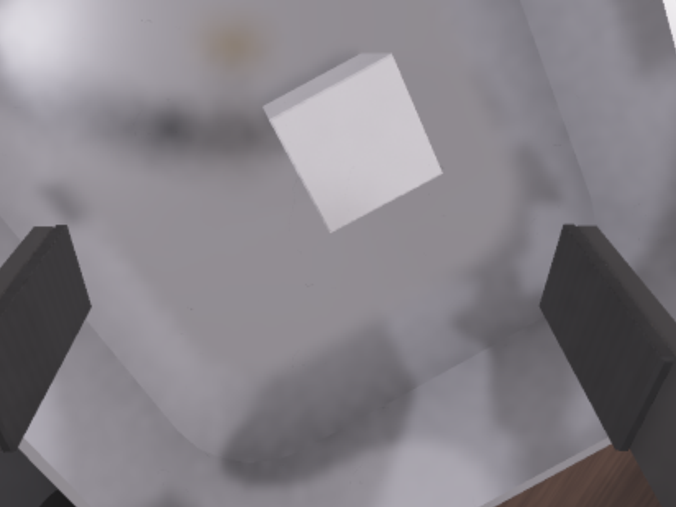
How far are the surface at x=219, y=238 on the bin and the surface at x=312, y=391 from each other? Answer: 3.7 inches
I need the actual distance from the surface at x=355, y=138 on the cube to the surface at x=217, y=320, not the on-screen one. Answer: 4.5 inches
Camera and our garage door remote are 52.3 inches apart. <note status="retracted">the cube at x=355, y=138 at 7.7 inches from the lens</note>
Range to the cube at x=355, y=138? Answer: 7.2 inches
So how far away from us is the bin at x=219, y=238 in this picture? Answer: 9.3 inches
